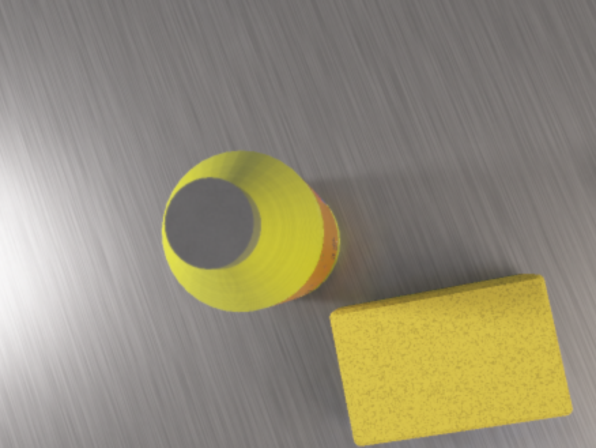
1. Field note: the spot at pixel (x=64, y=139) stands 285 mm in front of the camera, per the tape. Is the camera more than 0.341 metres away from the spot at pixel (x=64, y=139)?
no
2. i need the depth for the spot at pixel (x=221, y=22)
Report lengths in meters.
0.279
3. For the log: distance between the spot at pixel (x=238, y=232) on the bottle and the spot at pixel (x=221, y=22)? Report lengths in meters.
0.147
